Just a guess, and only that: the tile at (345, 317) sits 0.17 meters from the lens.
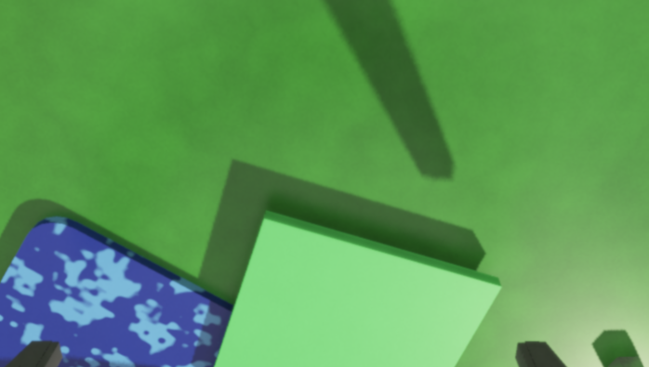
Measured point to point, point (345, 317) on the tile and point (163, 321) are 0.049 meters apart.
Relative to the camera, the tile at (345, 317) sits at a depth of 0.16 meters.
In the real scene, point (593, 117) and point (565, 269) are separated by 0.042 meters, point to point.
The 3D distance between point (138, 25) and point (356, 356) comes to 0.099 meters.
